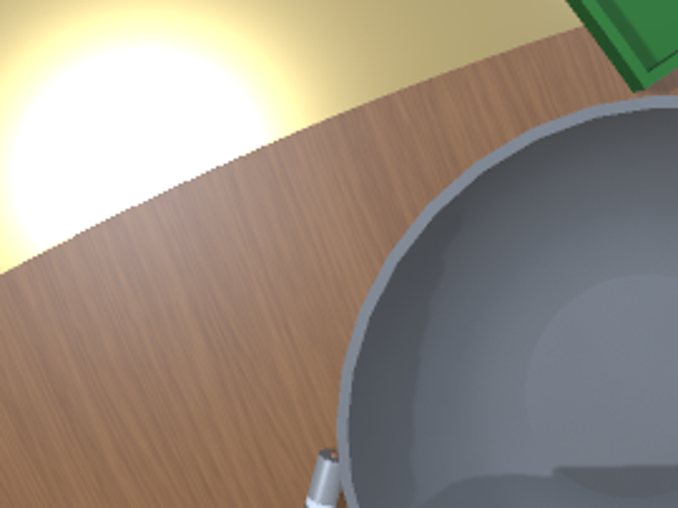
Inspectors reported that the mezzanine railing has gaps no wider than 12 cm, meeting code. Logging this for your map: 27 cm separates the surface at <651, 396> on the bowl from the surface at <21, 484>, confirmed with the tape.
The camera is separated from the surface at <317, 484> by 30 cm.
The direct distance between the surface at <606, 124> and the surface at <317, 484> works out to 17 cm.
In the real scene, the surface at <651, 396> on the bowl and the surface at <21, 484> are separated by 27 cm, point to point.
